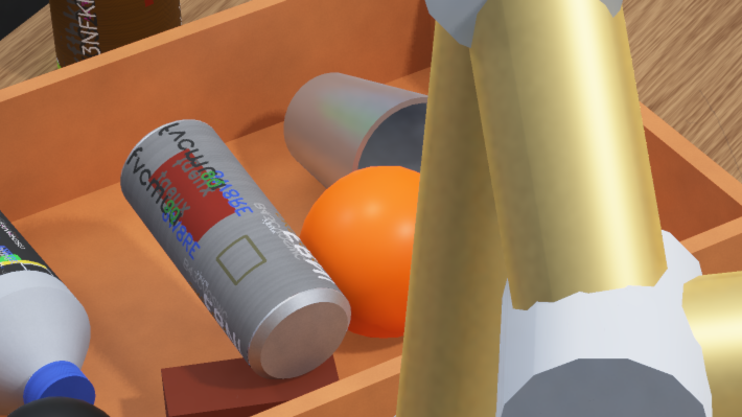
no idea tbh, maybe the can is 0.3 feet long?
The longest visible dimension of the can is 0.5 feet.
